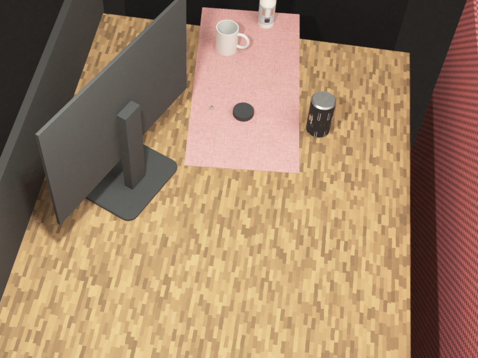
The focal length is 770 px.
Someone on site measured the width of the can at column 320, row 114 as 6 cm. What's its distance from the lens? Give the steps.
Actual size = 6.0 cm, as given
Edge pixels: (308, 111), (332, 116)
Size in pixels = √((332 − 308)² + (116 − 111)²) = 25 px
Depth = focal length × actual size ÷ size in pixels = 770 × 6.0 ÷ 25 = 184.8 cm
